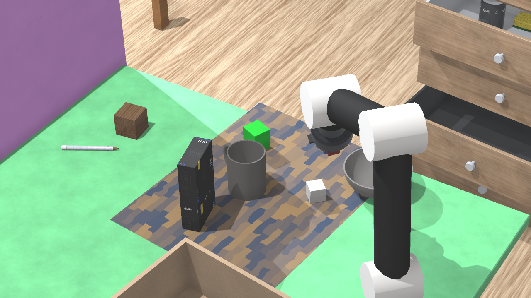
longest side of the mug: 0.13m
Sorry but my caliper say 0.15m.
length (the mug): 0.15m
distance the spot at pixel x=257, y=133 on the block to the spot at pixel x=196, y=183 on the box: 0.35m
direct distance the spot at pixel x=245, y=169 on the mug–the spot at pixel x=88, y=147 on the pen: 0.47m
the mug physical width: 0.09m
